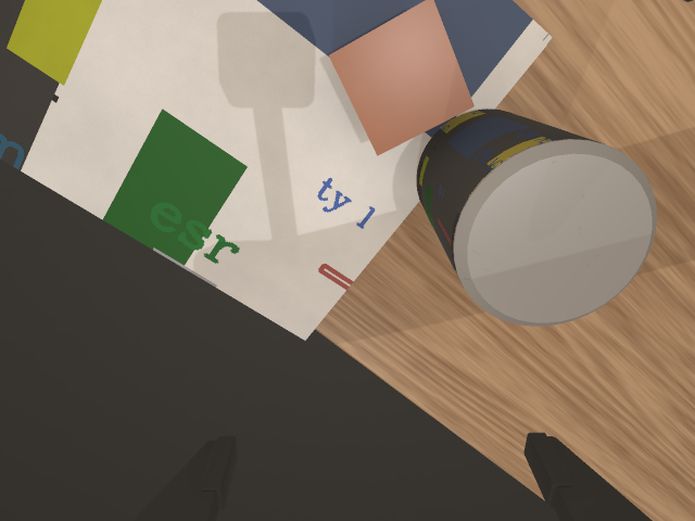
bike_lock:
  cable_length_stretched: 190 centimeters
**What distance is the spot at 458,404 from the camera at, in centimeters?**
about 33.6 cm

